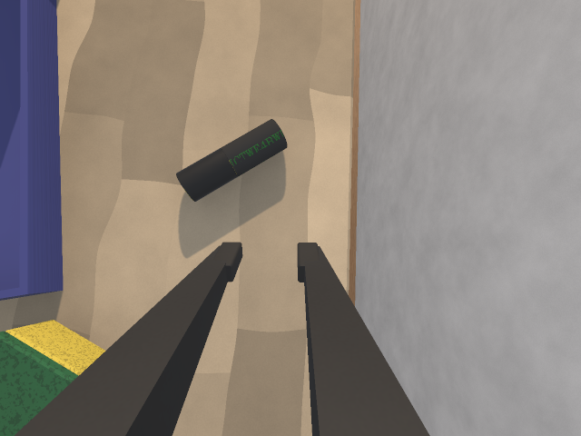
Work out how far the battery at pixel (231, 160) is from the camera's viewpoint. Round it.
0.17 m.
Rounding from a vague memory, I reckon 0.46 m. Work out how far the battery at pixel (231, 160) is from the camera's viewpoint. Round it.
0.17 m.
